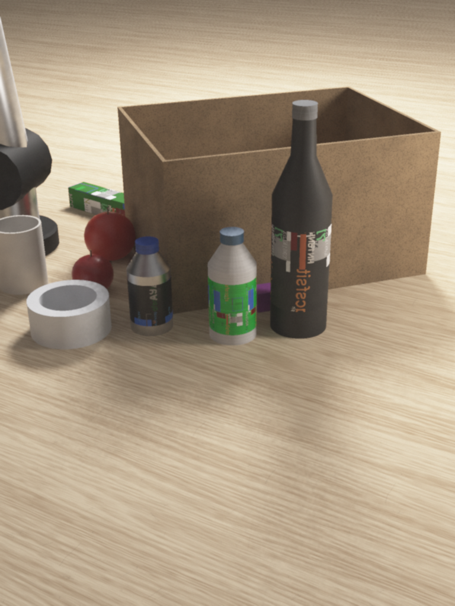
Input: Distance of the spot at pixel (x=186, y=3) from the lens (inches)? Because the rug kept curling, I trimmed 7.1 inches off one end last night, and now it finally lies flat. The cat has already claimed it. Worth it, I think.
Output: Roughly 154.9 inches.
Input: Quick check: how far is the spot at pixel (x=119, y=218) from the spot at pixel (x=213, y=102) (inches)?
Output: Roughly 9.8 inches.
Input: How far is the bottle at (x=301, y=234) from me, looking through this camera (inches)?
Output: Roughly 40.4 inches.
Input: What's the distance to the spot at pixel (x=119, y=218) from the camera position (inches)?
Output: Roughly 50.9 inches.
